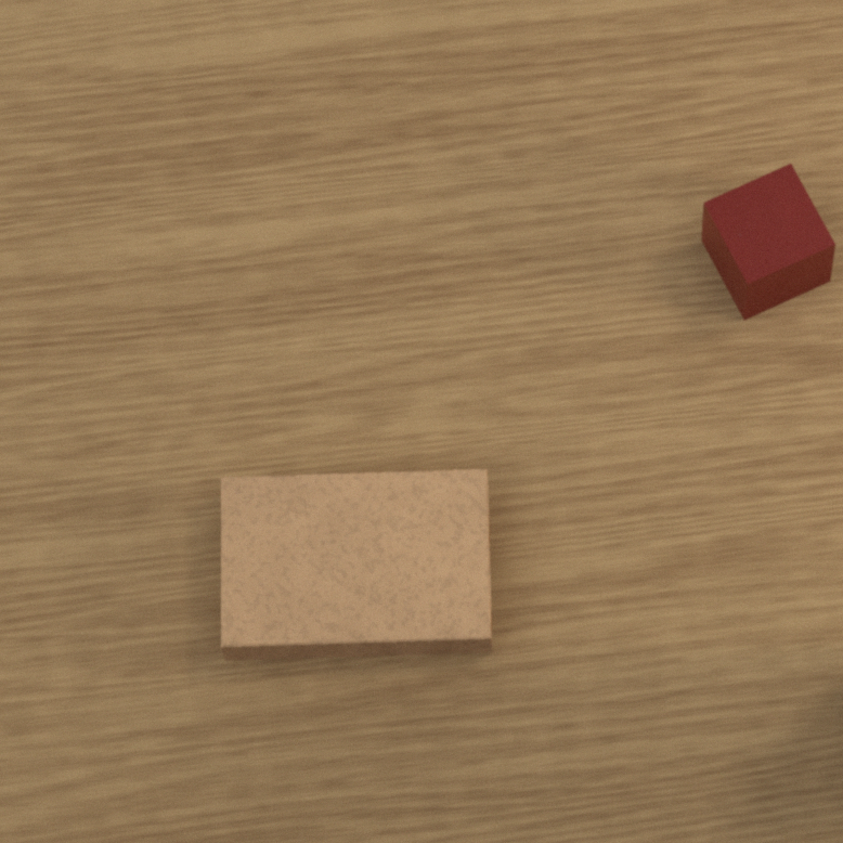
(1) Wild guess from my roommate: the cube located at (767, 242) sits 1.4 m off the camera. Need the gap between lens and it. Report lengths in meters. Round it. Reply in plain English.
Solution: The depth is 1.9 m.
